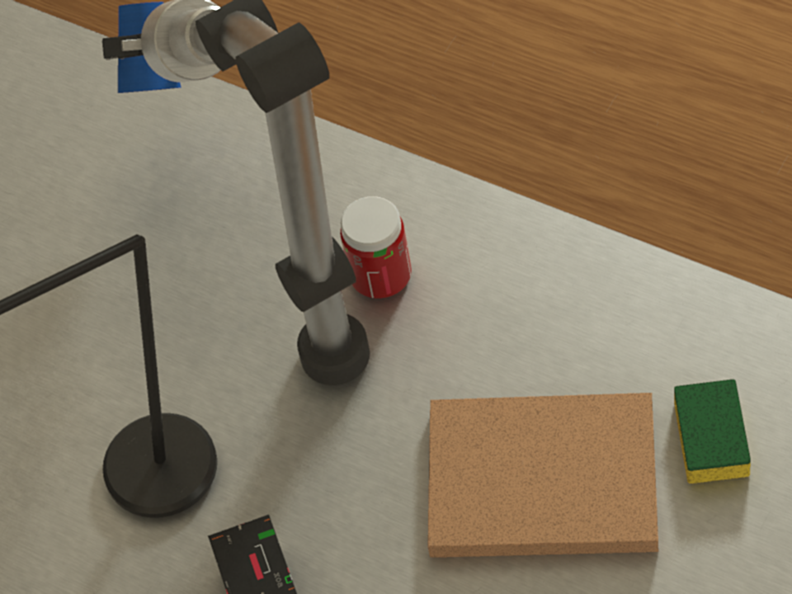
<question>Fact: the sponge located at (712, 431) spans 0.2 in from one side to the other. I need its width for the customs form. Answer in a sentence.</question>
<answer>It looks closer to 0.2 feet, so I'd double-check that 0.2 in.</answer>
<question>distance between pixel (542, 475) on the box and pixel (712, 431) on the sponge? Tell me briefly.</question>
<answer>Approximately 0.6 feet.</answer>
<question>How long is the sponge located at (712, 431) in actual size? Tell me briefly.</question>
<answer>Roughly 0.3 feet.</answer>
